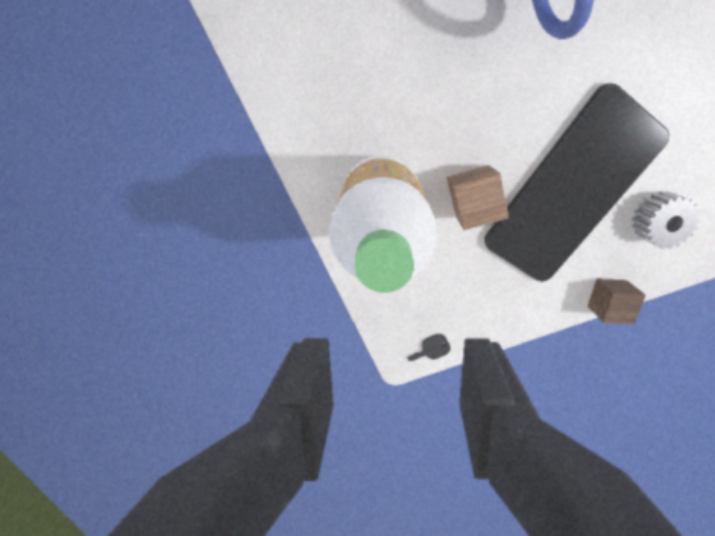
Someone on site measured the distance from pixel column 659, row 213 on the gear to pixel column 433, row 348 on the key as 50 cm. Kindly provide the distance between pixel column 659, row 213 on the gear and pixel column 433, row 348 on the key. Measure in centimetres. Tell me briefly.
It comes to 50 cm.
